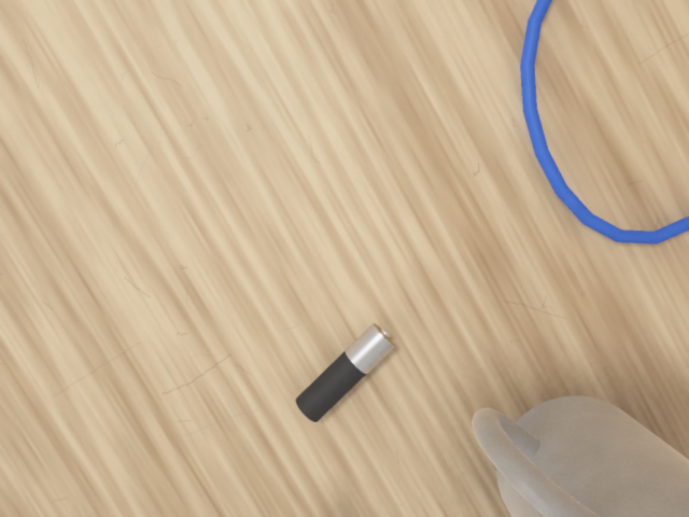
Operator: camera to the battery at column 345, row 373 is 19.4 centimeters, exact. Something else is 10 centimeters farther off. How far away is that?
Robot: Going by the figure you gave, it's 29.4 centimeters.
